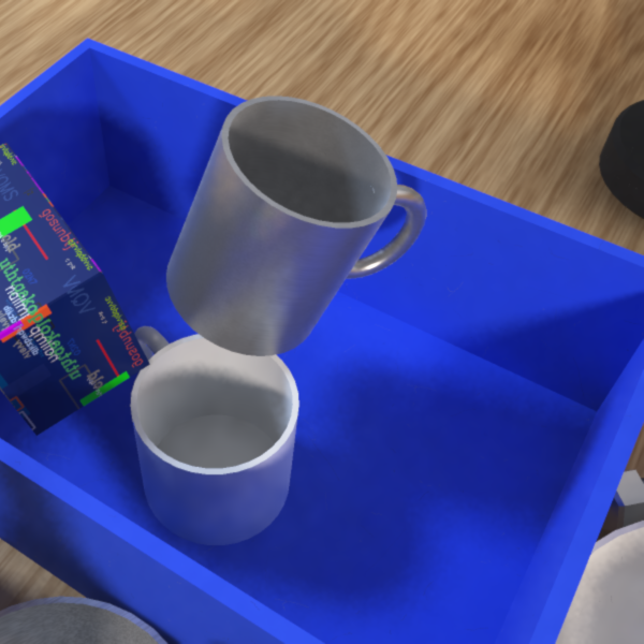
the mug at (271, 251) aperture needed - 9 cm.
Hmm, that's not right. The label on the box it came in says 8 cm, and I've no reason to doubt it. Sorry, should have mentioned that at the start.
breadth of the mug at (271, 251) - 8 cm.
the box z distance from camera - 34 cm.
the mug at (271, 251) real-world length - 11 cm.
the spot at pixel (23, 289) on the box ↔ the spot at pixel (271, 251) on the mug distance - 10 cm.
